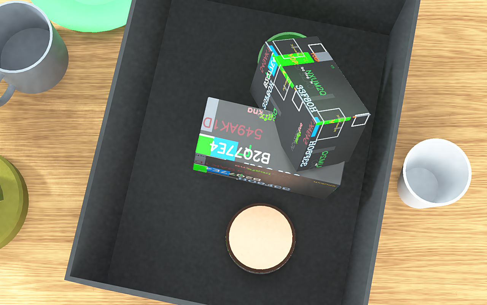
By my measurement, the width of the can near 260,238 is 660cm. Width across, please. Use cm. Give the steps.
660cm can't be right, so I'll go by the picture.
Distance from the camera ≈ 104.2 cm
Endpoints: (228, 249), (293, 227)
Size in pixels = √((293 - 228)² + (249 - 227)²) = 69 px
Focal length ≈ 860 px
True size = distance from the camera · size in pixels / focal length = 104.2 · 69 / 860 = 8.4 cm
